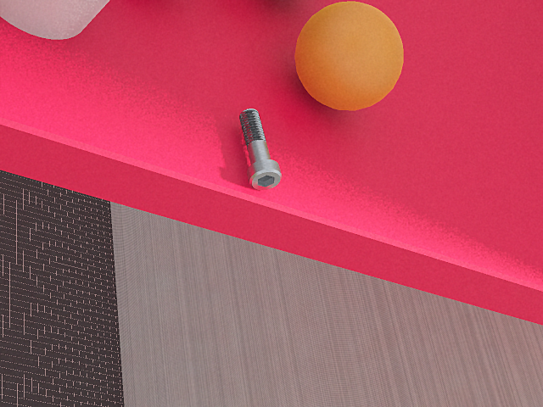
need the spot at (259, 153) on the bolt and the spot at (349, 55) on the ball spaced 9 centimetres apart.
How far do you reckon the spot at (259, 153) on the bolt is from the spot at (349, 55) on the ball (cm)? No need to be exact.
8
